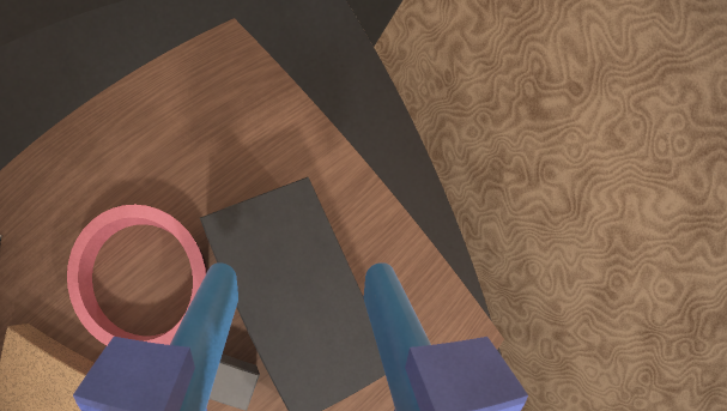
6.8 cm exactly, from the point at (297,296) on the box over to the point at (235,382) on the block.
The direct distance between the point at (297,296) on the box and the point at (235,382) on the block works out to 6.8 cm.
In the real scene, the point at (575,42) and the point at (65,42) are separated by 48 cm, point to point.
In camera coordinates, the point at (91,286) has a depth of 16.1 cm.
